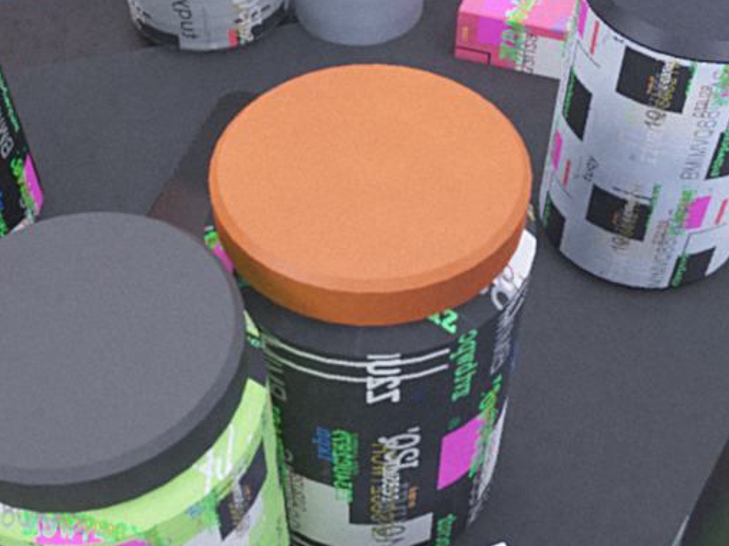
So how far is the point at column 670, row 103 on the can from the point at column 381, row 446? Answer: About 141 mm apart.
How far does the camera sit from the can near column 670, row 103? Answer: The camera is 315 mm from the can near column 670, row 103.
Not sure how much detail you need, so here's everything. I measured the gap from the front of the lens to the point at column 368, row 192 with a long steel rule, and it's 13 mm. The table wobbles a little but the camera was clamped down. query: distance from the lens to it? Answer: Roughly 230 mm. The 13 mm figure must have the wrong number or unit.
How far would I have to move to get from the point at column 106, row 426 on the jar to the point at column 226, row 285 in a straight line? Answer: Looks like 38 mm.
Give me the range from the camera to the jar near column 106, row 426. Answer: I'd say 189 mm.
